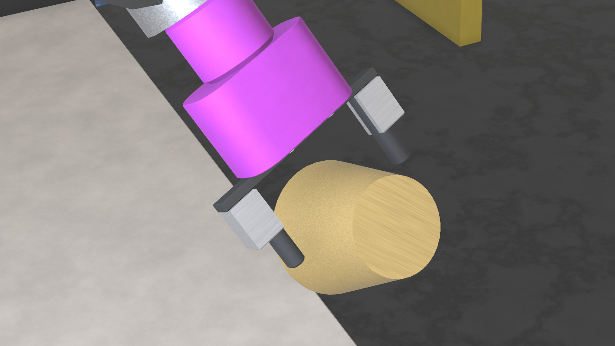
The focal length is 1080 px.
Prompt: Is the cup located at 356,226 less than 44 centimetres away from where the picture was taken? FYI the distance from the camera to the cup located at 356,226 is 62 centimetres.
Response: No

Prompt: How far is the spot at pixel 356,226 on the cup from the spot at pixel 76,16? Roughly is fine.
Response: About 127 centimetres

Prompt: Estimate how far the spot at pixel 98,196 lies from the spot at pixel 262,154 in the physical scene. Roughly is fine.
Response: About 75 centimetres

